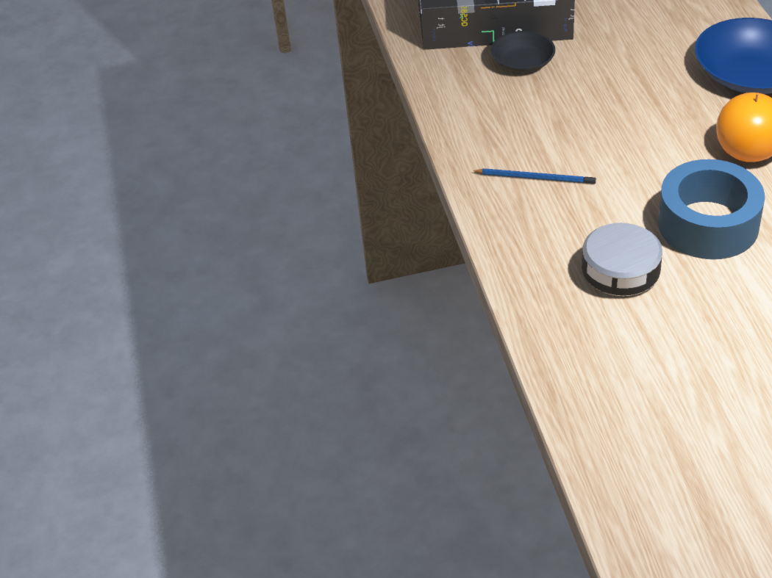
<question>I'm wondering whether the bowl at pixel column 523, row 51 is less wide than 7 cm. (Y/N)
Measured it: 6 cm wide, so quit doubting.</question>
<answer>Y</answer>
